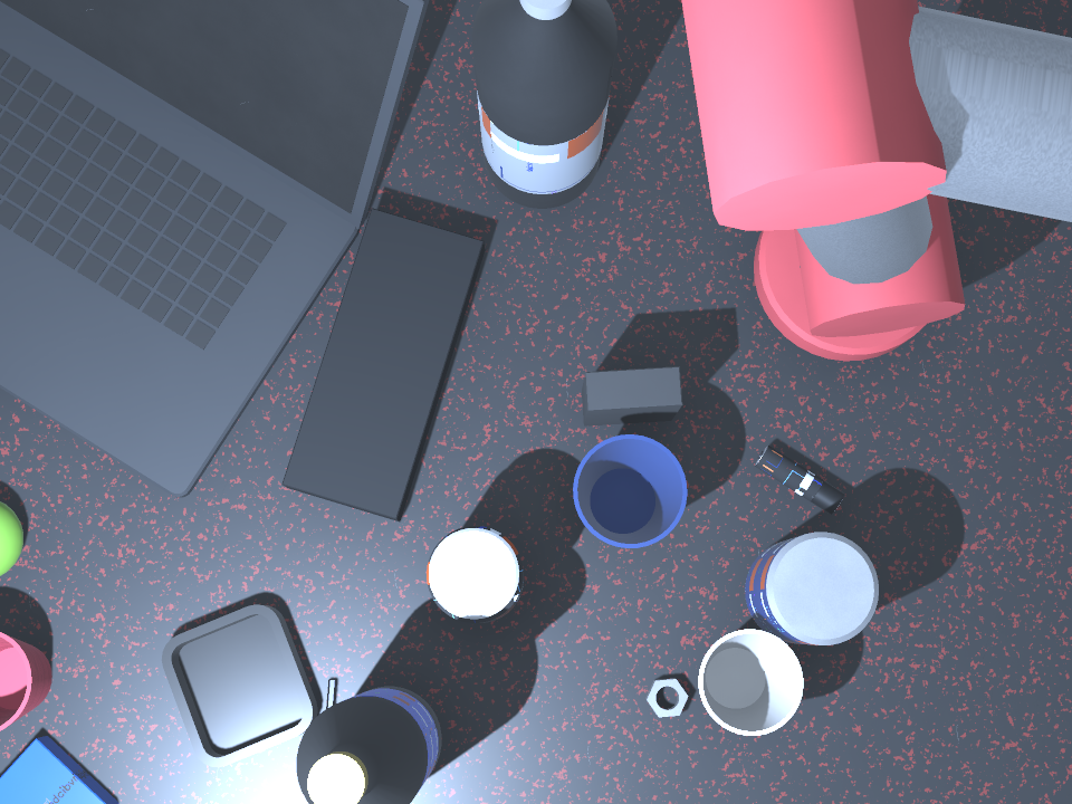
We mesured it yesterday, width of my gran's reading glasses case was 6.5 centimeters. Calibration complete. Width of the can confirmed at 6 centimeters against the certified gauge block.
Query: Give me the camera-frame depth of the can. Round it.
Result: 84 centimeters
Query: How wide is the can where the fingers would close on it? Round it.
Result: 6 centimeters
